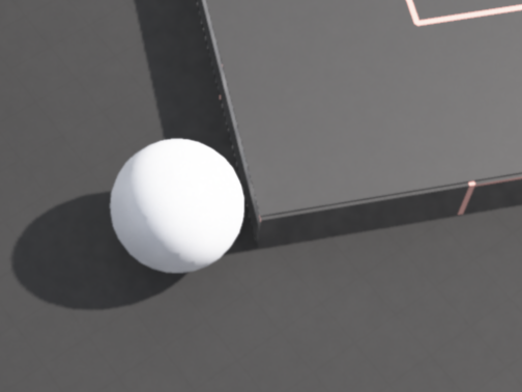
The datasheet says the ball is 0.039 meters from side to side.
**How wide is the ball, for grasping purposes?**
0.039 meters

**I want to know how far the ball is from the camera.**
0.372 meters

